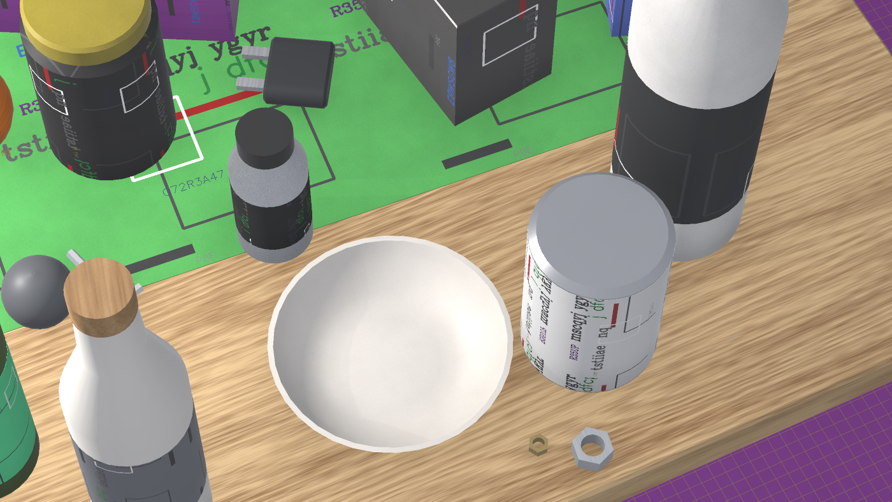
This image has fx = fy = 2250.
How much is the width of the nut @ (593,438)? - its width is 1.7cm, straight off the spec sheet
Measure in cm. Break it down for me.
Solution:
Actual size = 1.7 cm (given)
So the width is 1.7 cm.
